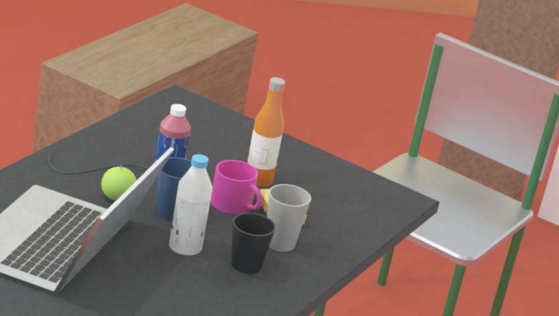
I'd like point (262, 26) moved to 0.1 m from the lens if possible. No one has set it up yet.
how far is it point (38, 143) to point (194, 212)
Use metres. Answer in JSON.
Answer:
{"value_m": 1.96}
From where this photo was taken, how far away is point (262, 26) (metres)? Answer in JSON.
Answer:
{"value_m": 6.15}
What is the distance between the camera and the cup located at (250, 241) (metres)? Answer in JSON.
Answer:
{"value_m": 2.68}
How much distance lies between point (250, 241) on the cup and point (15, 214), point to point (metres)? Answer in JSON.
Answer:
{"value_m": 0.45}
